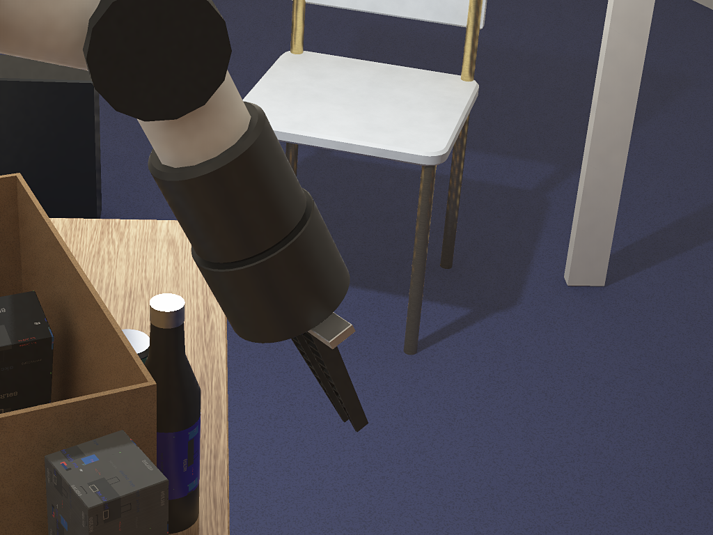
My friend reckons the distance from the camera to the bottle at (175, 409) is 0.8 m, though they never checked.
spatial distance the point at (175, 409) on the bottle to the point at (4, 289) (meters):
0.3
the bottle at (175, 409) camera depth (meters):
1.2
